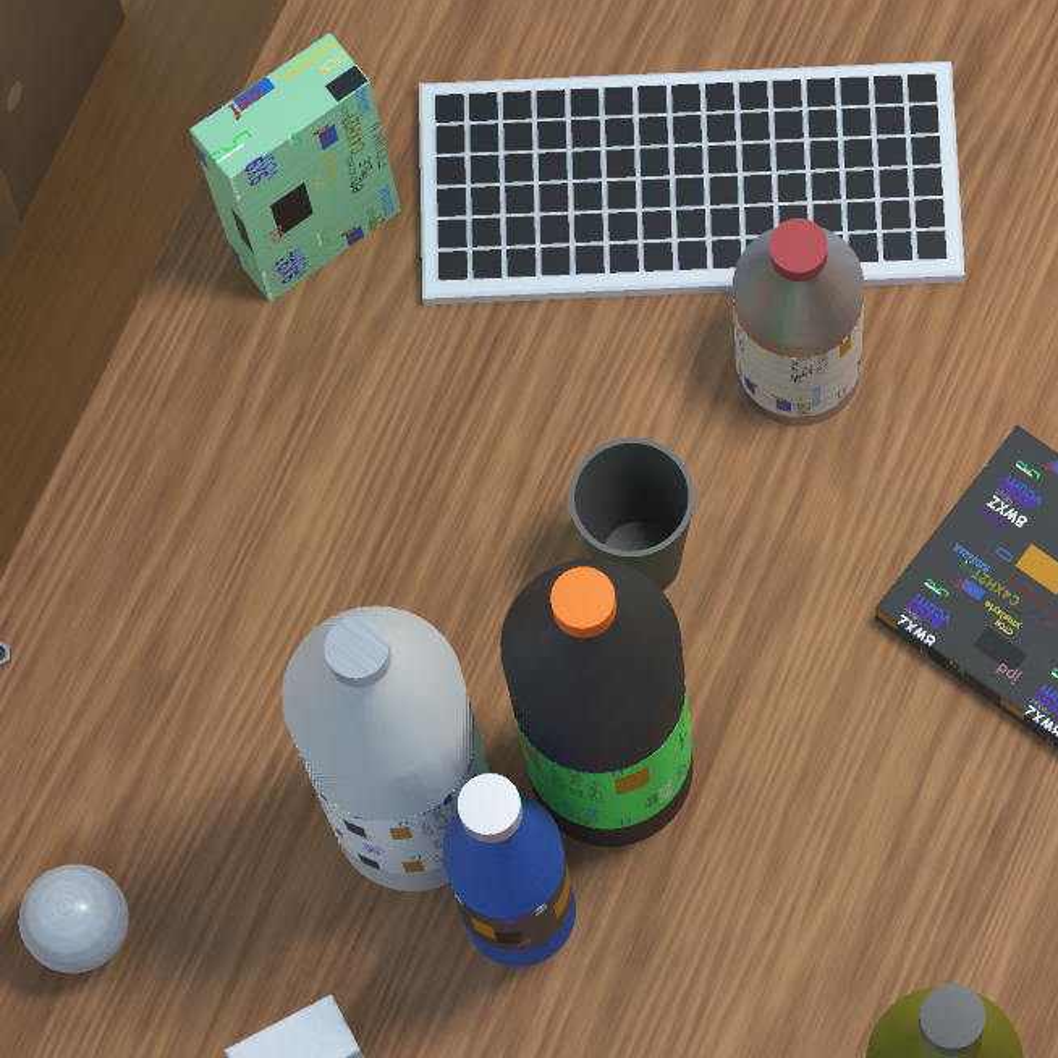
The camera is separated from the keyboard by 2.35 meters.
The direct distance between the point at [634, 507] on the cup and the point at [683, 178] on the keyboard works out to 0.2 meters.
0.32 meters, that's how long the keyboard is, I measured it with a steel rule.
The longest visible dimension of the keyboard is 0.32 meters.
